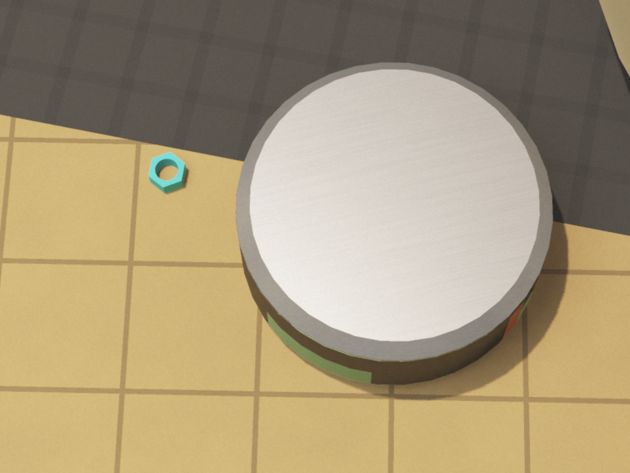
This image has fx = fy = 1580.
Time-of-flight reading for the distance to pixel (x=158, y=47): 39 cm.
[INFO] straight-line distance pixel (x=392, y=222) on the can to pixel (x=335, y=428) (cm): 5
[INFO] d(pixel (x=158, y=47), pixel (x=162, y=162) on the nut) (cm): 3.2
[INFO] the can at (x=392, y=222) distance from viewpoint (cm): 34.4
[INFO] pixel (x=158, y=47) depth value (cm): 39
